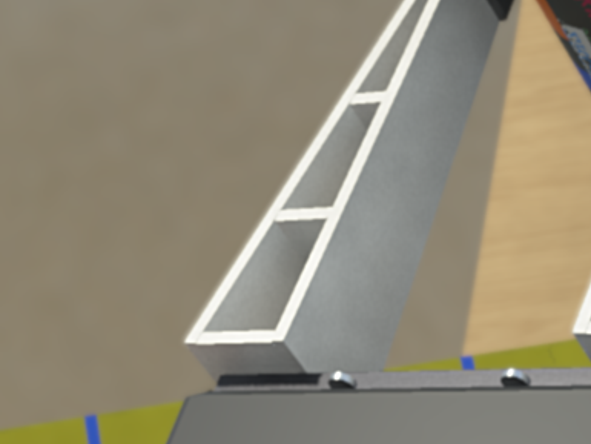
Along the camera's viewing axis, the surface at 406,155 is 55.1cm out.
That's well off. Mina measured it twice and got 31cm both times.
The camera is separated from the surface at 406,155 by 31cm.
